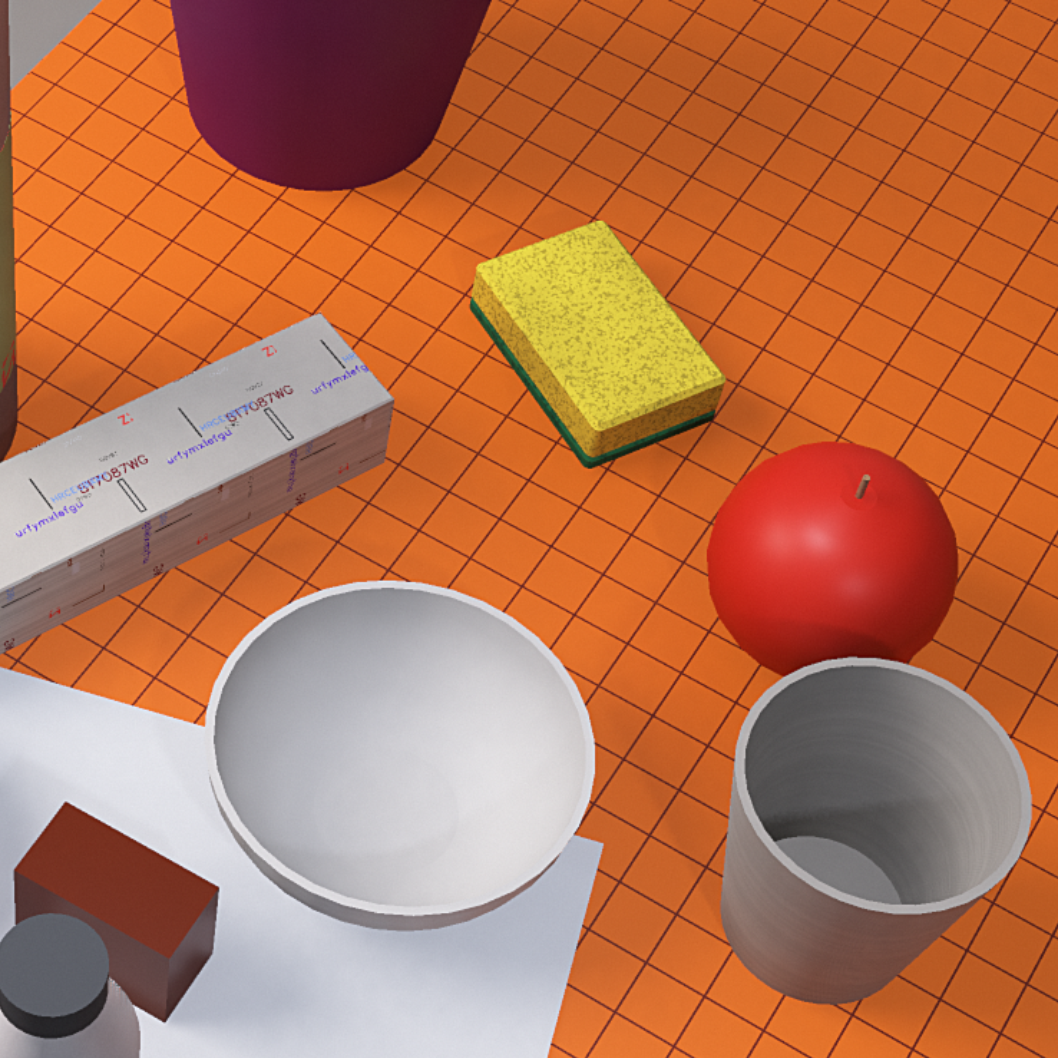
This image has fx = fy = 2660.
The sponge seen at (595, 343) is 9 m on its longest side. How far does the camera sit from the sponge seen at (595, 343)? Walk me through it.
9 m can't be right, so I'll go by the picture.
Actual span ≈ 9.1 cm
Edge pixels: (528, 246), (666, 438)
Span in pixels = sqrt((666 - 528)^2 + (438 - 246)^2) = 236 px
Distance from the camera = focal length * actual span / span in pixels = 2660 * 9.1 / 236 = 102.6 cm
